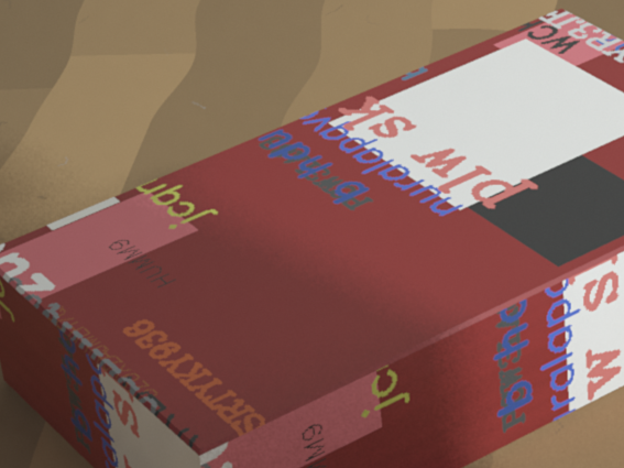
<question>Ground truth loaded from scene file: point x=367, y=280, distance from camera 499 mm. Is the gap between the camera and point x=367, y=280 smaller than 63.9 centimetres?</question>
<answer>yes</answer>
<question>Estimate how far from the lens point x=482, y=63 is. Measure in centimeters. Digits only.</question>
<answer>57.2</answer>
